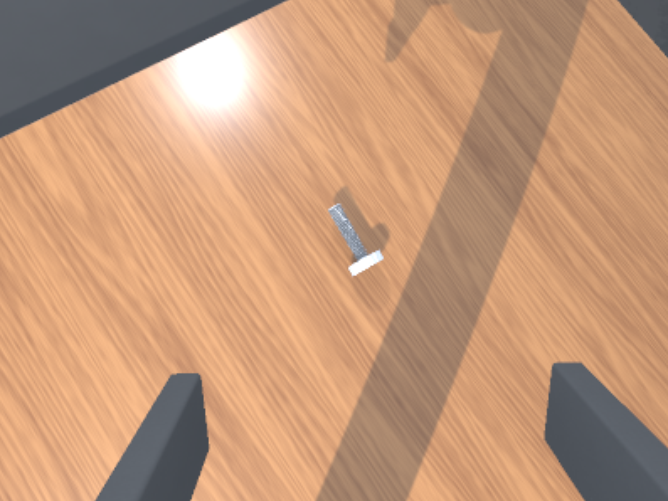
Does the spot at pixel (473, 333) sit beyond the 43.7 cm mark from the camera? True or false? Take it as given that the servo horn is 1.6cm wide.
false
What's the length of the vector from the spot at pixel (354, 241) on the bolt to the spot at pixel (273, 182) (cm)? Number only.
8.6
